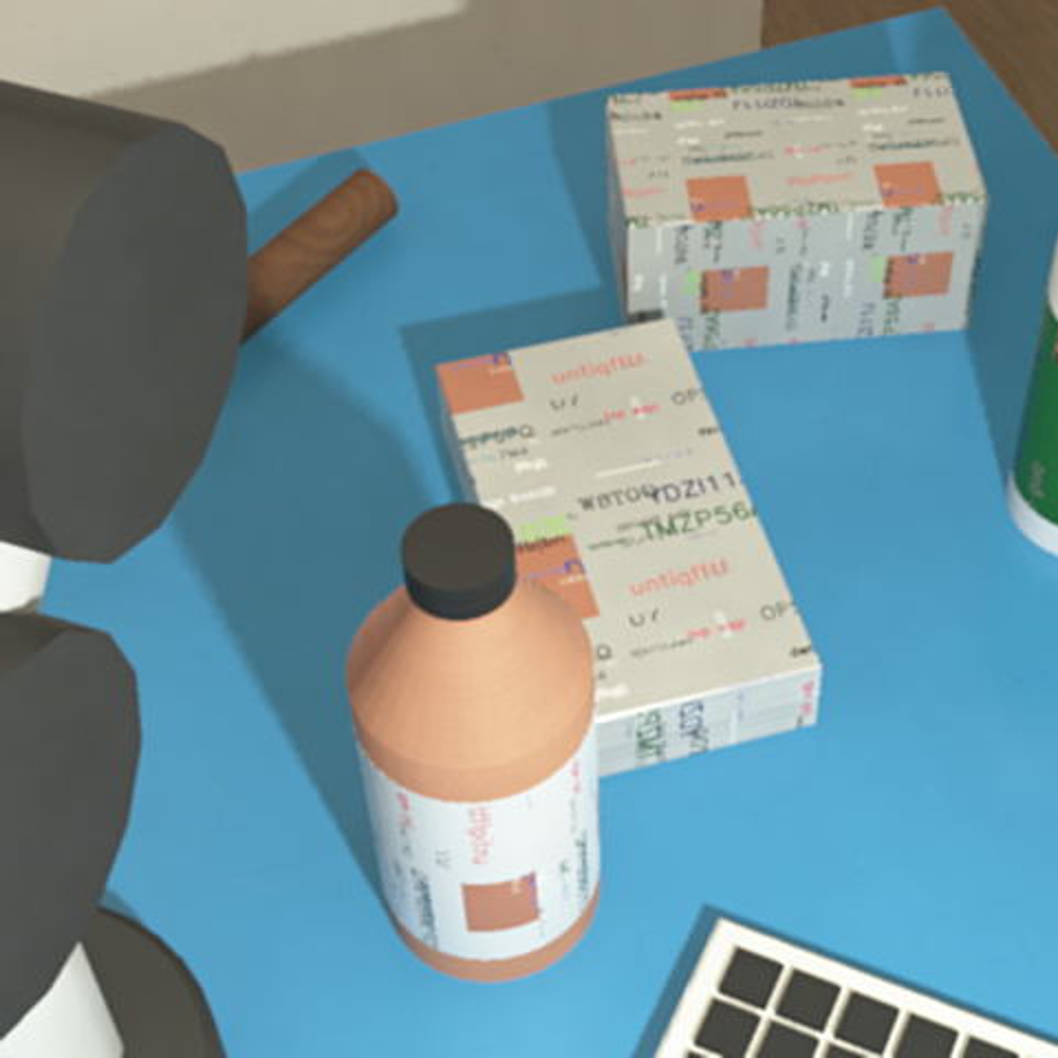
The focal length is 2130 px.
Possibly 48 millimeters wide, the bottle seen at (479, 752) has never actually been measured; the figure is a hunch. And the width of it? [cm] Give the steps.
Distance from the camera: about 59.9 cm
Opposite edges: (358, 746), (596, 738)
Span in the image = sqrt((596 - 358)^2 + (746 - 738)^2) = 238 px
Actual span = distance from the camera * span in the image / focal length = 59.9 * 238 / 2130 = 6.7 cm
